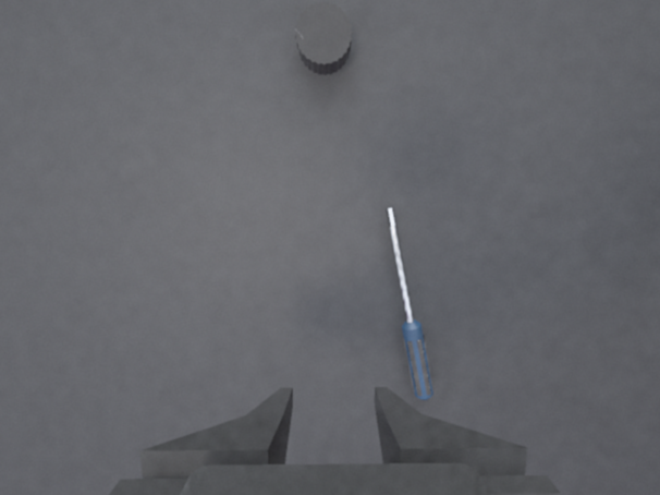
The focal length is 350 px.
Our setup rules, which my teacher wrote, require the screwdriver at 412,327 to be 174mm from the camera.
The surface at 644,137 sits 189mm from the camera.
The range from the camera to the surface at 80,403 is 221mm.
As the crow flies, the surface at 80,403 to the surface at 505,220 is 283mm.
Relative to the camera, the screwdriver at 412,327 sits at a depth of 198mm.
